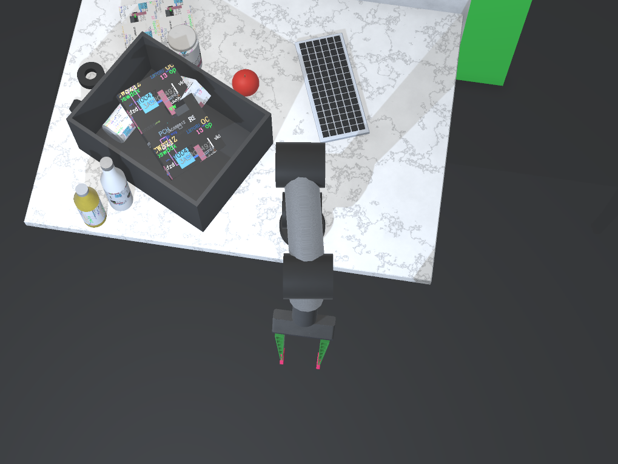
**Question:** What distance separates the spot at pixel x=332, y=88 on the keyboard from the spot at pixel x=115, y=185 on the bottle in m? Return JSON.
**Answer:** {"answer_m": 0.64}

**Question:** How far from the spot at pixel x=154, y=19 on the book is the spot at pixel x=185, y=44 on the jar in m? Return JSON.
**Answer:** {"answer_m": 0.21}

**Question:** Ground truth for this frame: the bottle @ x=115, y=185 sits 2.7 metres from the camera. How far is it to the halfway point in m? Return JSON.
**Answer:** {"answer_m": 1.35}

